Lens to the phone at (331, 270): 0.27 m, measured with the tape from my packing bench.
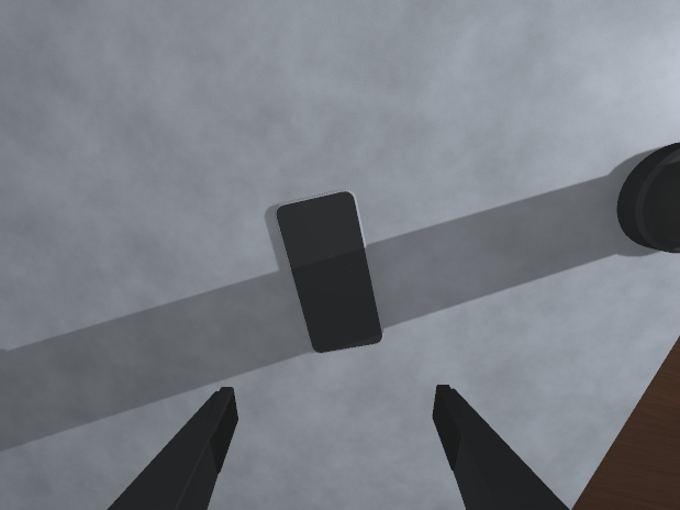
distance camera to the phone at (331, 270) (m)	0.27
